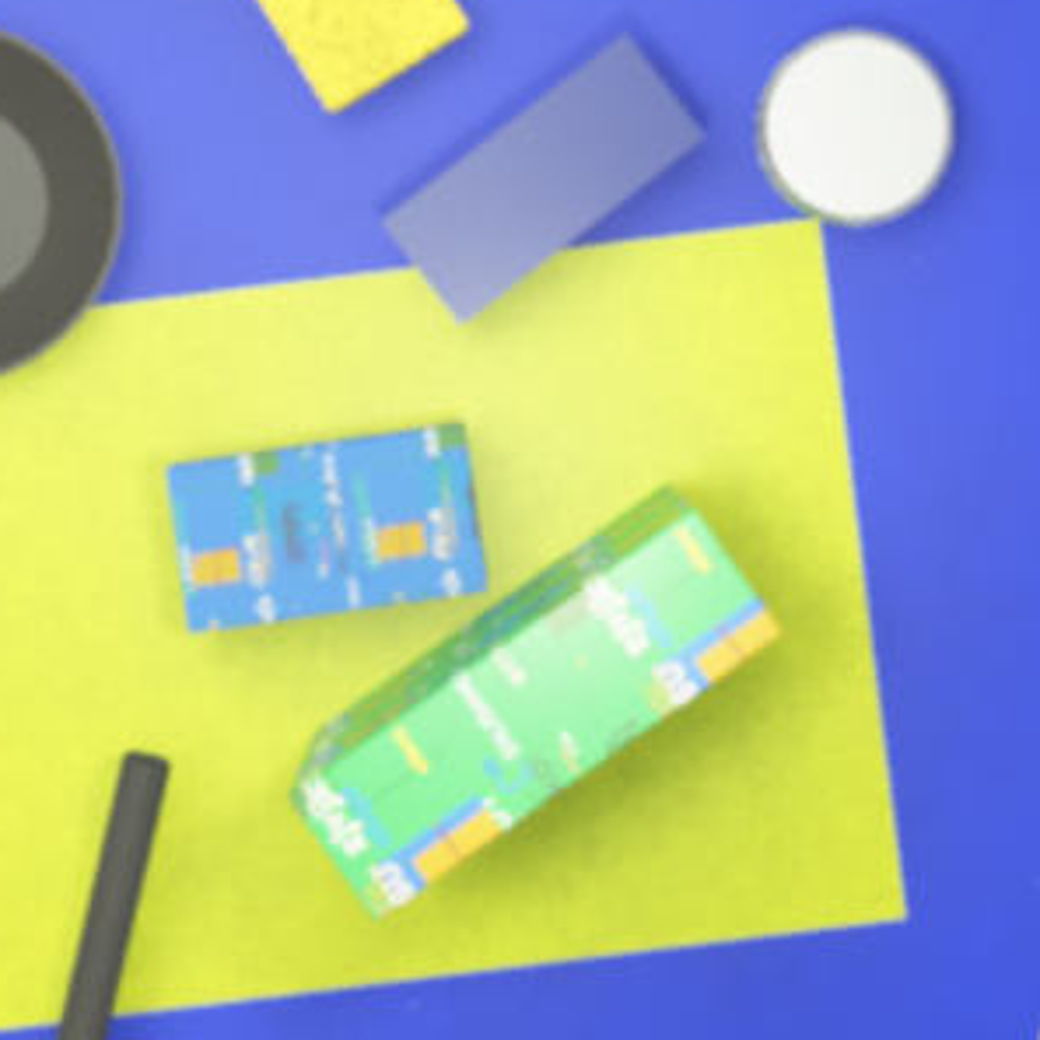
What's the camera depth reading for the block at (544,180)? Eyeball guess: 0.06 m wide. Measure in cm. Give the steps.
Real span ≈ 5.4 cm
Edges: (505, 130), (582, 230)
Span in pixels = √((582 - 505)² + (230 - 130)²) = 126 px
Focal length ≈ 4760 px
Depth = focal length × real span / span in pixels = 4760 × 5.4 / 126 = 204.0 cm
